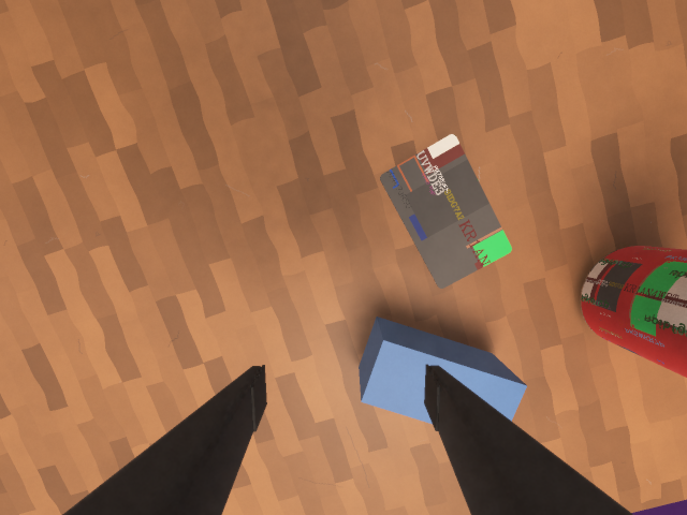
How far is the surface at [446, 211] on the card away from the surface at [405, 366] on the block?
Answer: My estimate is 99 mm.
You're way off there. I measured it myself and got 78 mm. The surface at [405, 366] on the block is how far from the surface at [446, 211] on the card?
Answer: The stated value is 78 mm.
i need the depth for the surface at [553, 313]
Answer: 153 mm from the camera.
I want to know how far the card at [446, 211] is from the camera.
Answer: That's 146 mm.
